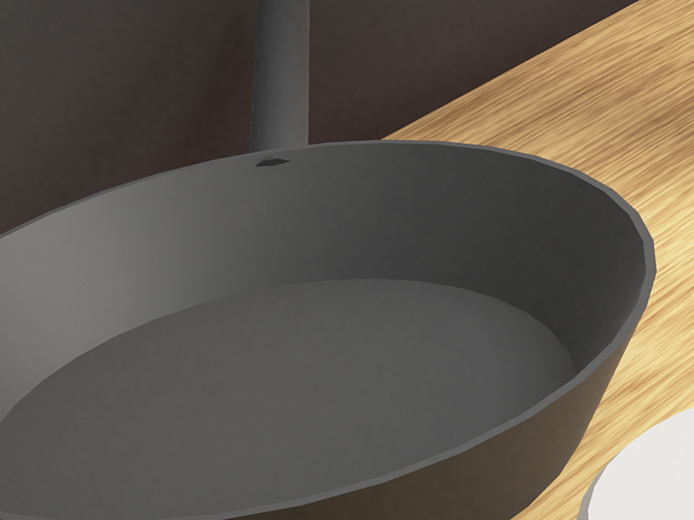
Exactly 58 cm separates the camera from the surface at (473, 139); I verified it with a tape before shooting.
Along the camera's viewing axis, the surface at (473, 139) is 58 cm out.
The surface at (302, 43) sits 55.9 cm from the camera.
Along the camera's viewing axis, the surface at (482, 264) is 47.4 cm out.
